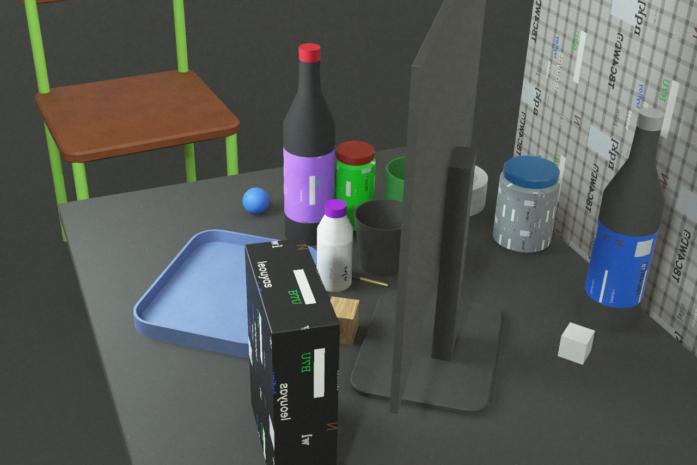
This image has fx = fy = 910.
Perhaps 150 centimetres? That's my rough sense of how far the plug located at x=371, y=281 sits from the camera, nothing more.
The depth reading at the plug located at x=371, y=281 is 130 centimetres.
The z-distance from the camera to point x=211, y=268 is 132 centimetres.
